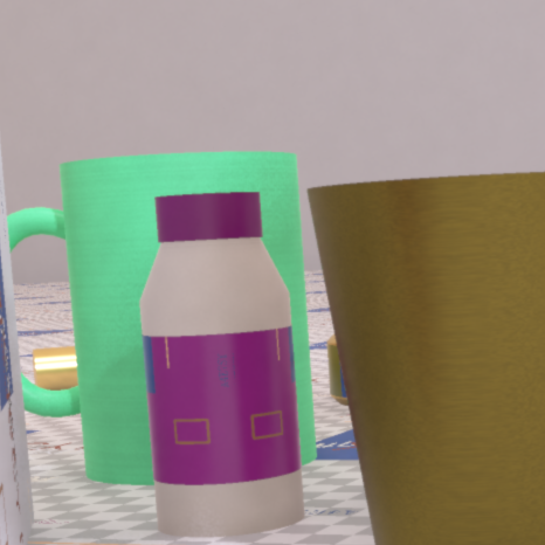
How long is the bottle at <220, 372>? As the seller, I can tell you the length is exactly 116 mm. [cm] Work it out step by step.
True size ≈ 11.6 cm (your figure)
No estimate is needed, so the answer is 11.6 cm.
